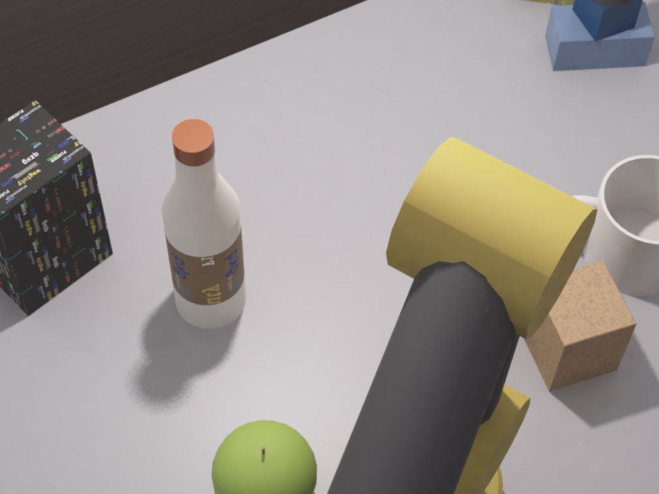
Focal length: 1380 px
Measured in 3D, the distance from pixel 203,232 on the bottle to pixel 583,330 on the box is 0.305 metres.
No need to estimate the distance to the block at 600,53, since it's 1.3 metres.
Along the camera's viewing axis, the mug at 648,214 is 1.226 metres out.
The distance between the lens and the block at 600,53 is 1.3 metres.
